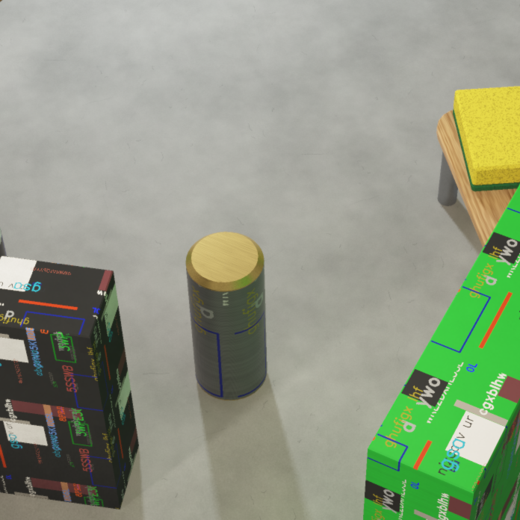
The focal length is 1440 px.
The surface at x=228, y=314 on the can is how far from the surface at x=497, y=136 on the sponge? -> 26 cm
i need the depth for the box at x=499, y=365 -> The depth is 73.1 cm.
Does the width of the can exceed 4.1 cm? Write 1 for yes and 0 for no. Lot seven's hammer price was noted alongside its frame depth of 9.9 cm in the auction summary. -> 1
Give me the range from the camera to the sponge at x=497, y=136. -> It's about 109.5 cm away.
